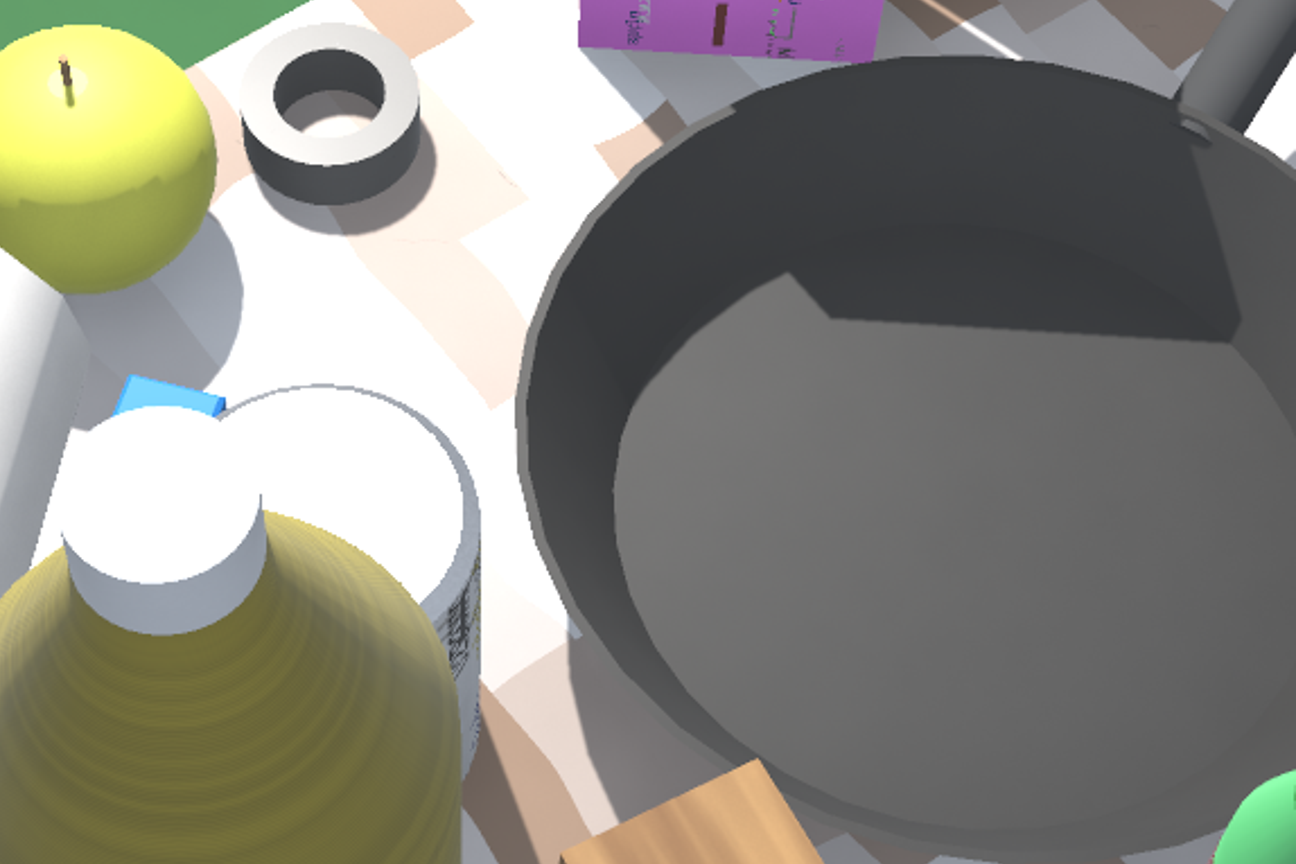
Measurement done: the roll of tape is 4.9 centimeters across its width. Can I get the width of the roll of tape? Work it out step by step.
True size = 4.9 cm, as given
There's nothing to calculate: the width is 4.9 cm.
